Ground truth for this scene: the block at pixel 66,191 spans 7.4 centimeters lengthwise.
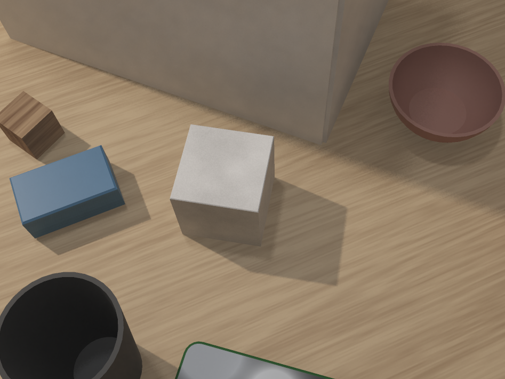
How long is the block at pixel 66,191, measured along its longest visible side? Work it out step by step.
Real size ≈ 7.4 cm (given)
So the length is 7.4 cm.
